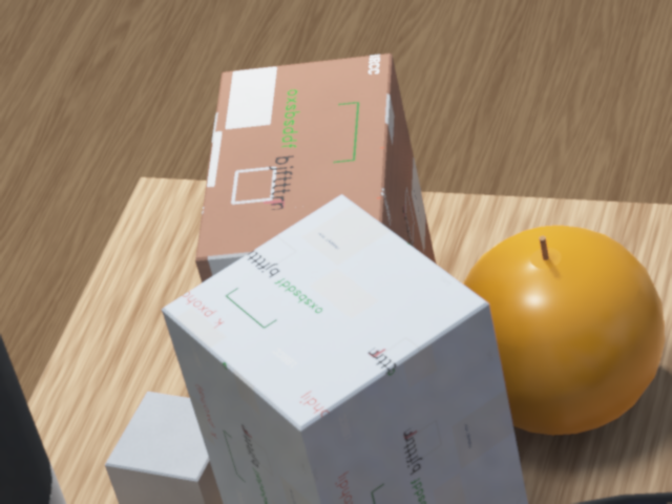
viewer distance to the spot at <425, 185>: 208 centimetres
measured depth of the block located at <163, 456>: 90 centimetres
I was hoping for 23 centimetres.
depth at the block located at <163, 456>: 90 centimetres
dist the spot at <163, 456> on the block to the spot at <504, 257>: 15 centimetres
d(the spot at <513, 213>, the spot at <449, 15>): 125 centimetres
